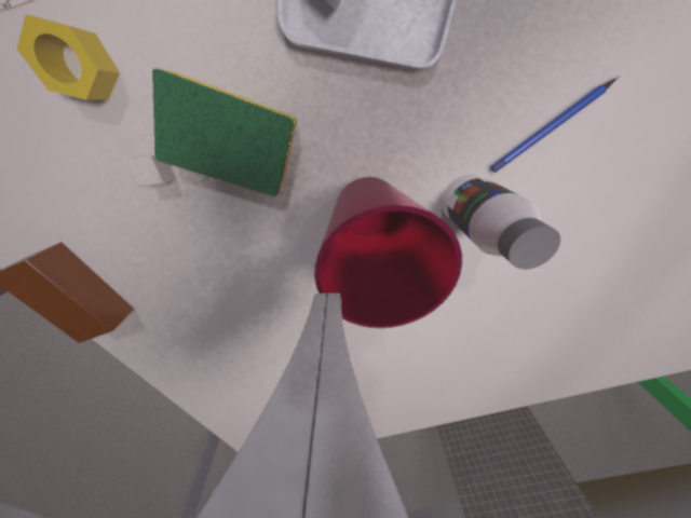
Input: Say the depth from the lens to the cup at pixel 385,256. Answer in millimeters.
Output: Roughly 223 millimetres.
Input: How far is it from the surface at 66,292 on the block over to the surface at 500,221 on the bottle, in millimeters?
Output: Roughly 365 millimetres.
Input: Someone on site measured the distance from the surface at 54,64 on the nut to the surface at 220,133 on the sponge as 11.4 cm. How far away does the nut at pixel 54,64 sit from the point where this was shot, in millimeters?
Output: Roughly 174 millimetres.
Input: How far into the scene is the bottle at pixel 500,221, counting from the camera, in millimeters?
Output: Roughly 170 millimetres.
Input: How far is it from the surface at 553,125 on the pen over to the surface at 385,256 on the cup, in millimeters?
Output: Roughly 167 millimetres.
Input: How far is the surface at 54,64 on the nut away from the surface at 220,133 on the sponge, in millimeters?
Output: 114 millimetres.
